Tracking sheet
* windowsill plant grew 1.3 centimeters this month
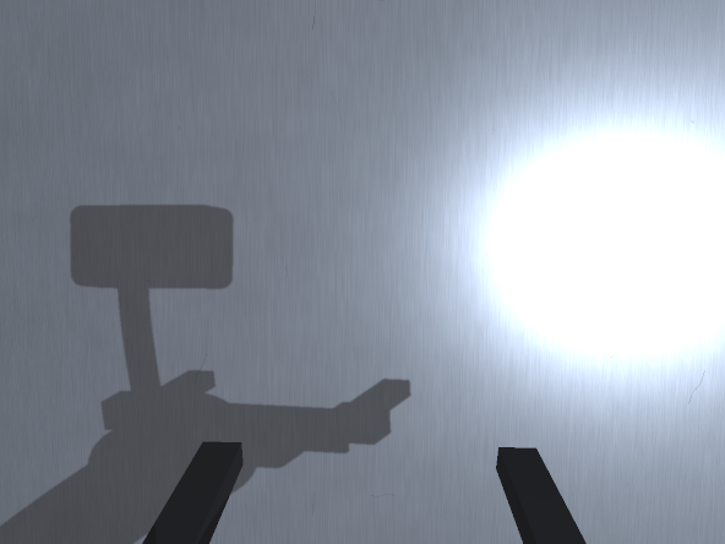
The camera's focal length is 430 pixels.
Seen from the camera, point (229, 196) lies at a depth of 26.5 centimeters.
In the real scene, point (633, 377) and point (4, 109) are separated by 41.5 centimeters, point to point.
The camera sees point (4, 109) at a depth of 28.2 centimeters.
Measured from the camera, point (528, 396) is 24.7 centimeters away.
